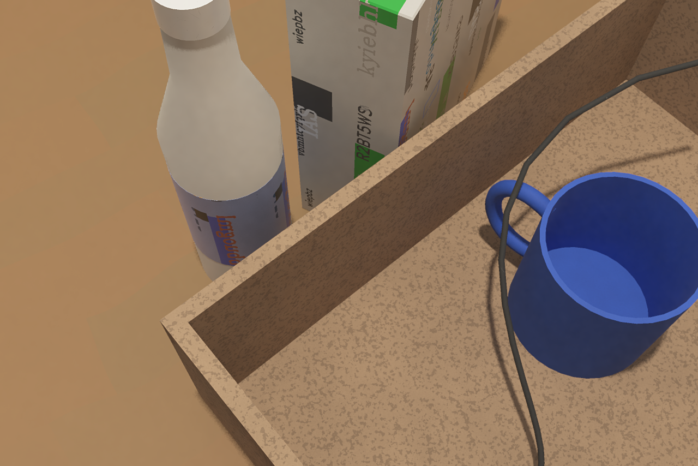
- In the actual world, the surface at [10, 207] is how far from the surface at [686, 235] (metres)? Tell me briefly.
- Around 0.42 m, point to point.
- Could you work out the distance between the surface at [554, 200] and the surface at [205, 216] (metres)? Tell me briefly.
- Approximately 0.18 m.
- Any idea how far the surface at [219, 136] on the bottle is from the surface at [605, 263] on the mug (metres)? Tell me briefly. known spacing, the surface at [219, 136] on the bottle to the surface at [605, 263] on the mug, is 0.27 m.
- Straight line: 0.27 m.
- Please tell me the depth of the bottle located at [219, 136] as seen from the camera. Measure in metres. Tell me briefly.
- Depth: 0.36 m.
